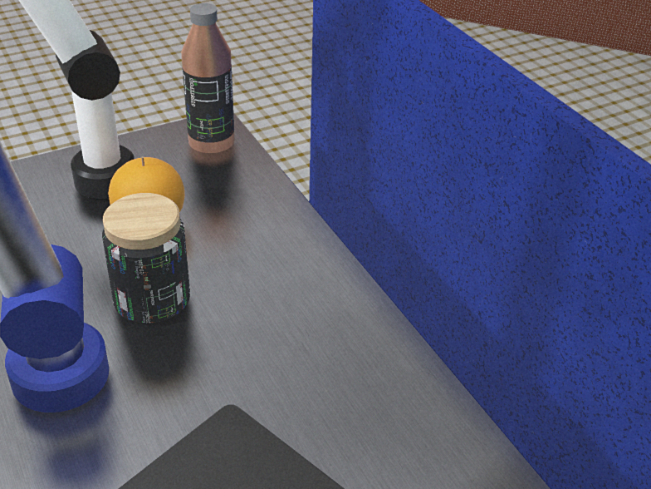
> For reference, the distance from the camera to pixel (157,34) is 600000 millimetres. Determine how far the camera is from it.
That 600000 millimetres doesn't fit this picture. I'd estimate 3043 millimetres.
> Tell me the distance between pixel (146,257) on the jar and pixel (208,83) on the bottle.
about 297 millimetres
